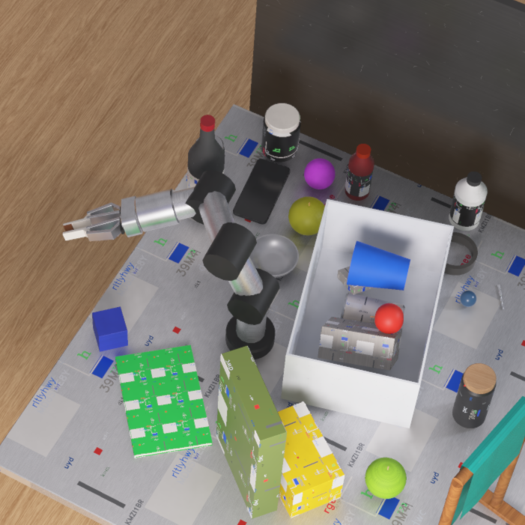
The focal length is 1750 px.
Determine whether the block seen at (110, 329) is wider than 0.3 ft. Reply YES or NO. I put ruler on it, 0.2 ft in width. NO
